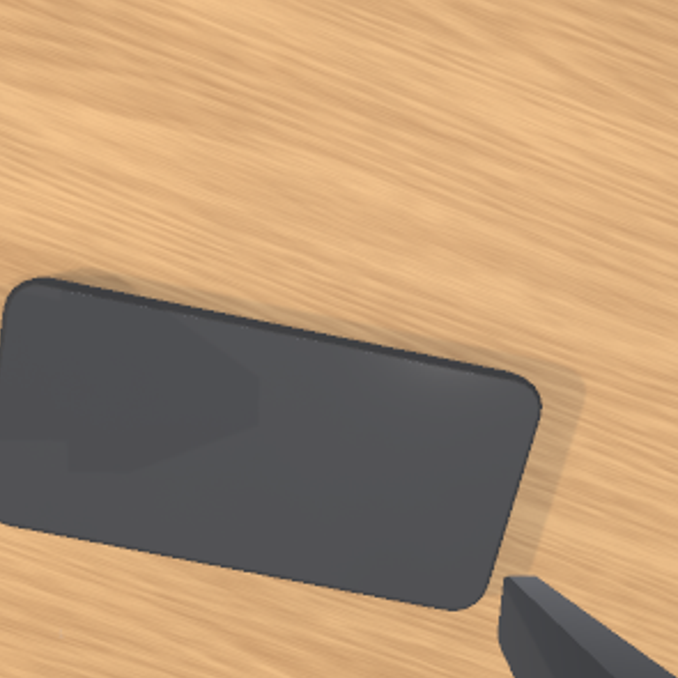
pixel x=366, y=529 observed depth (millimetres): 218
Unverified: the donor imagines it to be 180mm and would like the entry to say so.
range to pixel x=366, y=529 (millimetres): 218
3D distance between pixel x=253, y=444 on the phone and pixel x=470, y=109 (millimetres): 110
